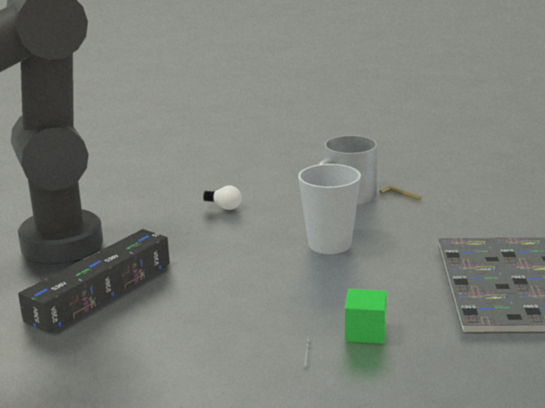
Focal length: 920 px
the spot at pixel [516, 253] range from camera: 1.177m.
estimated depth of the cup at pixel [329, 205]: 1.177m.
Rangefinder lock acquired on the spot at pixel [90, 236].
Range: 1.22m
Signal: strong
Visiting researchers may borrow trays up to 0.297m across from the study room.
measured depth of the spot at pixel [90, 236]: 1.22m.
